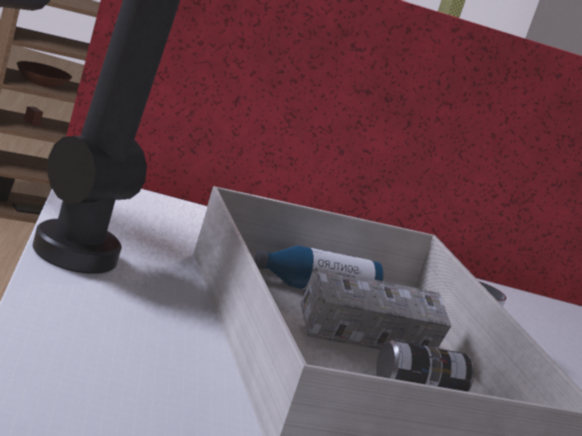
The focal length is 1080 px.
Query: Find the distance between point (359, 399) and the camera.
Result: 1.22 metres
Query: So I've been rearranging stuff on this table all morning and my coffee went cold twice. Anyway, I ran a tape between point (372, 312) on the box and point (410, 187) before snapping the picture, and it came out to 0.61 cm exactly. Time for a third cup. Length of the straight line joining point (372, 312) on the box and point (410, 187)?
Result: About 0.61 metres, going by the photo. Is 0.61 cm a typo?
